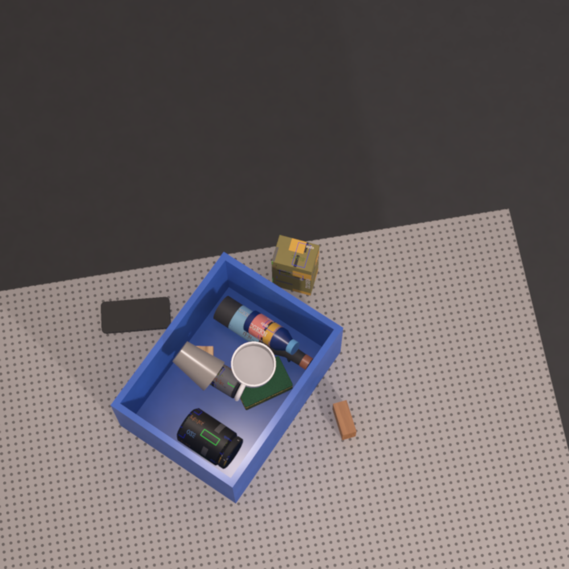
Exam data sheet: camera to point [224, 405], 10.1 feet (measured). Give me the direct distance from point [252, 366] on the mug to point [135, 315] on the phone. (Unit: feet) 1.1
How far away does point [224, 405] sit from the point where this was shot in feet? 10.1
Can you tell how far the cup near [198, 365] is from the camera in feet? 9.5
